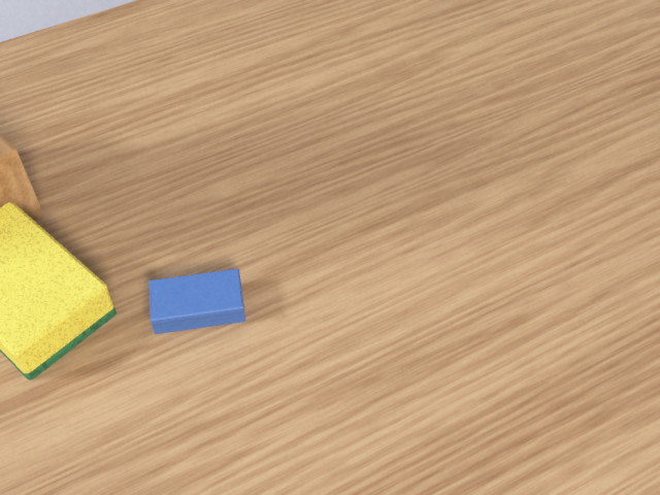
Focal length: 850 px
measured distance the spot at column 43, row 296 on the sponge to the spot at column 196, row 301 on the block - 8 centimetres
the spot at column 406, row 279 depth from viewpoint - 50 centimetres
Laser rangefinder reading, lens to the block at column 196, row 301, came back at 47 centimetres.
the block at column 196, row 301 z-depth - 47 centimetres
